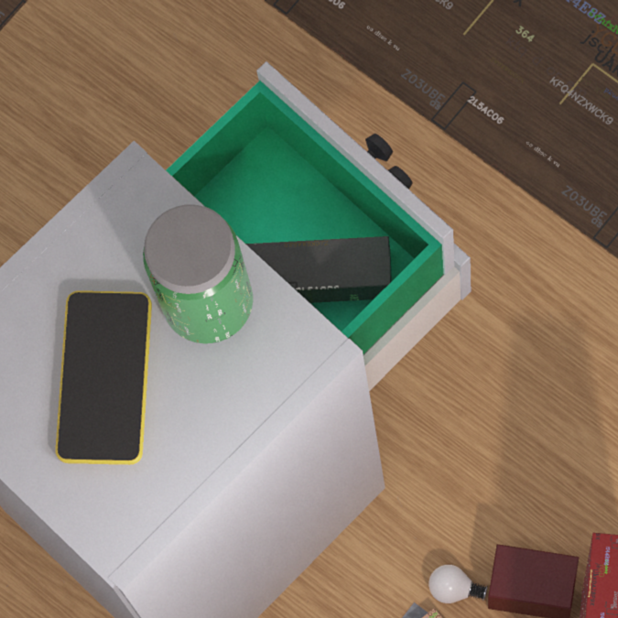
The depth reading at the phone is 2.15 m.
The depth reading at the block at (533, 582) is 2.55 m.
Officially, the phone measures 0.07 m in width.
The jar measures 0.07 m across.
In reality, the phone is 0.07 m wide.
